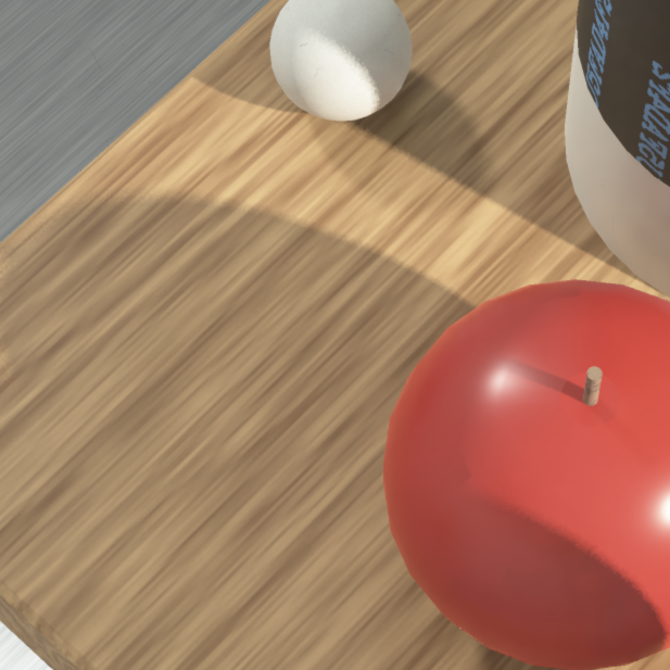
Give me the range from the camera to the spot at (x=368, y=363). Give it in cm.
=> 47.3 centimeters.
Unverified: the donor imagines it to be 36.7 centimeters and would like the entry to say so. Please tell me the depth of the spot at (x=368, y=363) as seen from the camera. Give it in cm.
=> 47.3 centimeters.
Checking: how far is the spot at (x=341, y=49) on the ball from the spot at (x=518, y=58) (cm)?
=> 4.8 centimeters.
